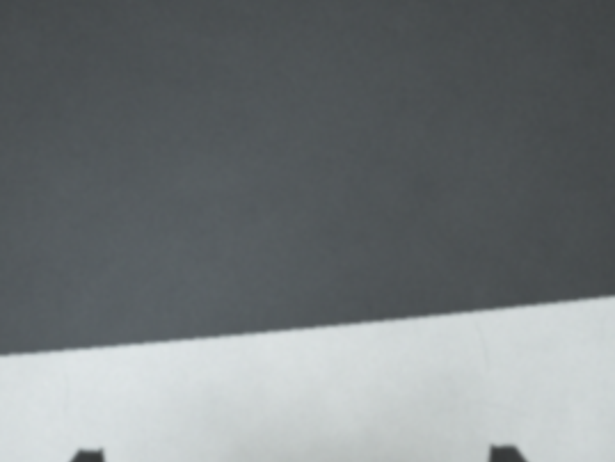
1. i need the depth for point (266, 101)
0.246 m.
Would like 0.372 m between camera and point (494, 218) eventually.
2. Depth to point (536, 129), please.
0.264 m.
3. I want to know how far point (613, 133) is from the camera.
0.272 m.
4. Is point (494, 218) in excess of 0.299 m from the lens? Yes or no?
No.
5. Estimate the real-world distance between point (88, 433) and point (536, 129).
0.247 m.
